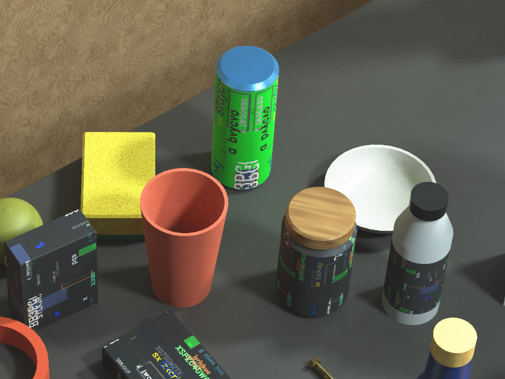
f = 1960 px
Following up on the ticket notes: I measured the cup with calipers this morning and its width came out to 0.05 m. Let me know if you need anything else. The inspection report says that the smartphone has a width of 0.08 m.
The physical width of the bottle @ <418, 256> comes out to 0.04 m.
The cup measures 0.05 m across.
